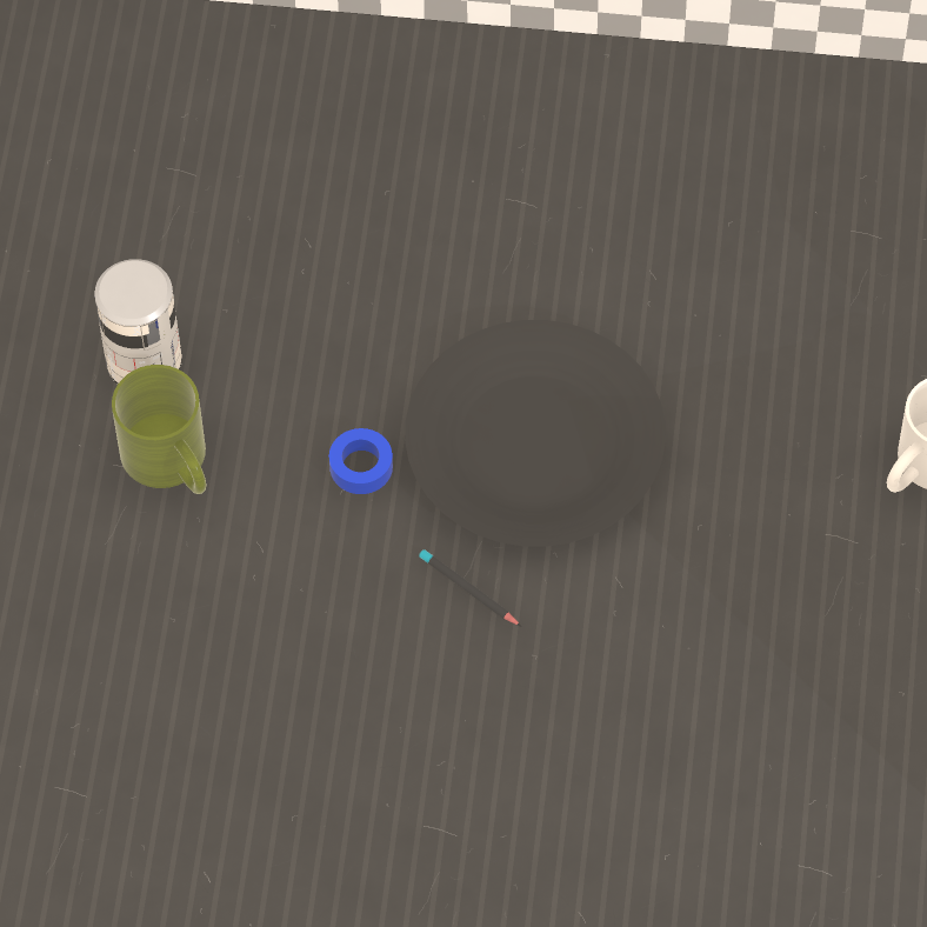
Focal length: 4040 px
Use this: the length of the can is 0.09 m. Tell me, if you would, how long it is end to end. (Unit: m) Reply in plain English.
It's 0.09 m.

